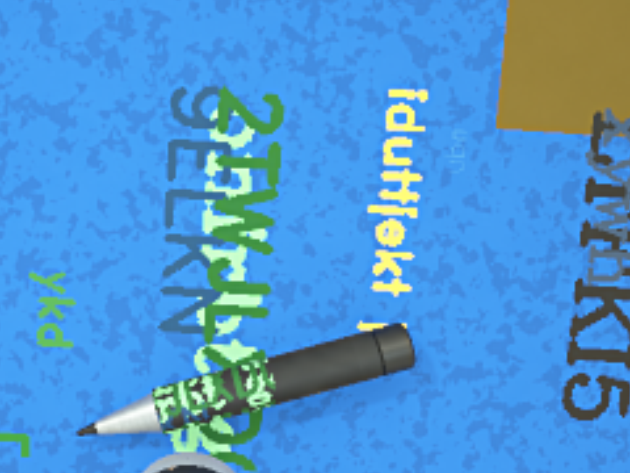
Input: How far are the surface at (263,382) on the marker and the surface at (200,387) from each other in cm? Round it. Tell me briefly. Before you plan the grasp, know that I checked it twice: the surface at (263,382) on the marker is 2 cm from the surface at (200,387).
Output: According to the information above, 2 cm.
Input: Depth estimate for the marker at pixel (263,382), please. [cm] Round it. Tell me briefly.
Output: Depth: 23 cm.
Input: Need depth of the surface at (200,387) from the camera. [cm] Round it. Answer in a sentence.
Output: The camera is 23 cm from the surface at (200,387).
